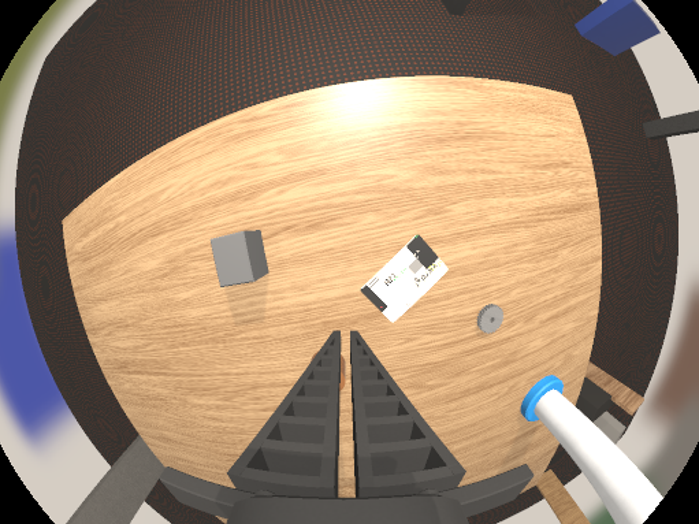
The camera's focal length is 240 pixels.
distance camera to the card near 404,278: 25.5 cm
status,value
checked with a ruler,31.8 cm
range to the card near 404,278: 31.8 cm
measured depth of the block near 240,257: 25.4 cm
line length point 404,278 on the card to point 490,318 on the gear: 15.1 cm
